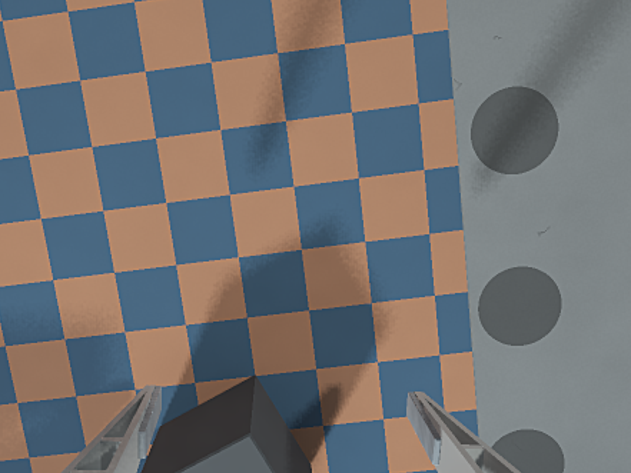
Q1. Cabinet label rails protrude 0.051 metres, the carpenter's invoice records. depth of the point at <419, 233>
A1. Roughly 0.184 metres.

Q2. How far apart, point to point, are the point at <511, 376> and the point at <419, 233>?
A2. About 0.06 metres apart.

